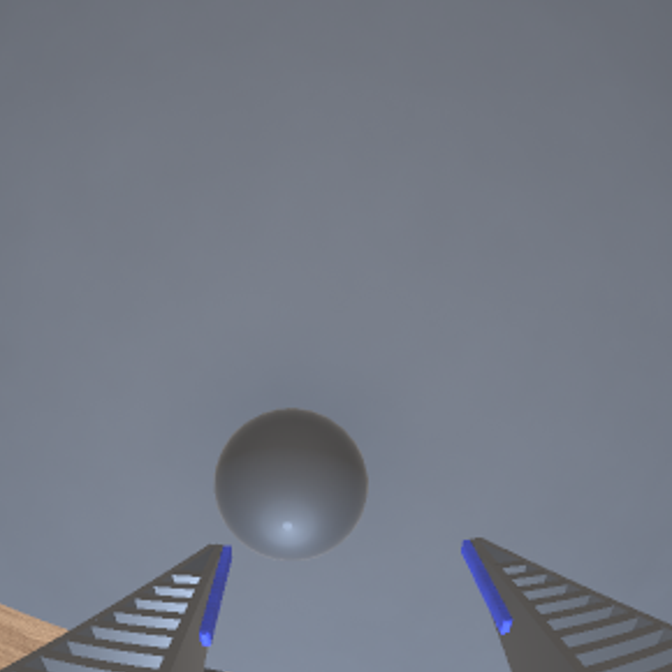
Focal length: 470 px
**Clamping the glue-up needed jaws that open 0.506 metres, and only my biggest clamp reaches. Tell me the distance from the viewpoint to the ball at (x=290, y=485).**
0.137 metres

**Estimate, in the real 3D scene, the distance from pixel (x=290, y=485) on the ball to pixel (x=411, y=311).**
0.085 metres

